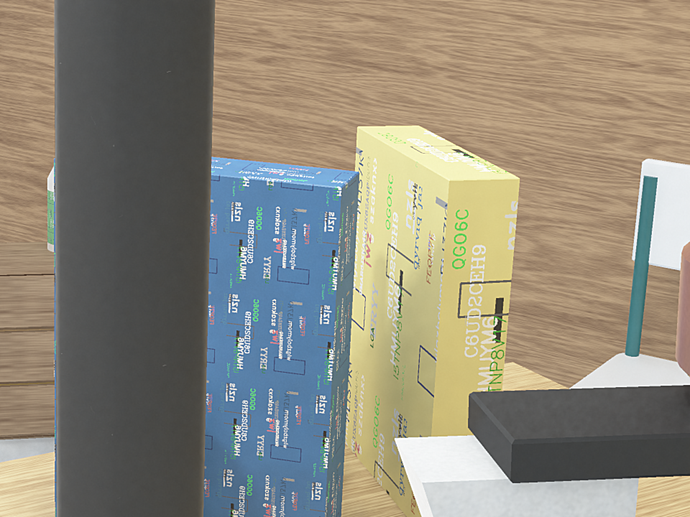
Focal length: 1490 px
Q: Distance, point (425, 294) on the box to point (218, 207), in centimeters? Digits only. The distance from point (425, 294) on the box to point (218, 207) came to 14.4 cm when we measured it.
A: 14.4
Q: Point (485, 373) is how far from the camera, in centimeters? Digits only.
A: 83.5
